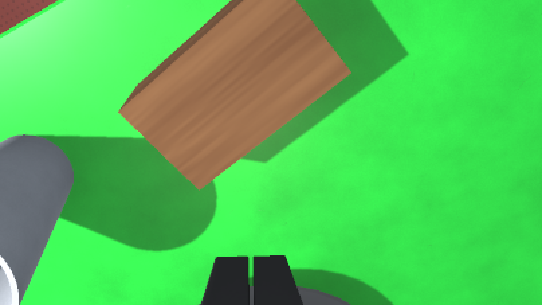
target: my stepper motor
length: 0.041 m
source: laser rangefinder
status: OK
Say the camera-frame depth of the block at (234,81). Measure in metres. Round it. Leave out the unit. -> 0.23
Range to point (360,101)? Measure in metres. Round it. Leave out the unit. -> 0.29
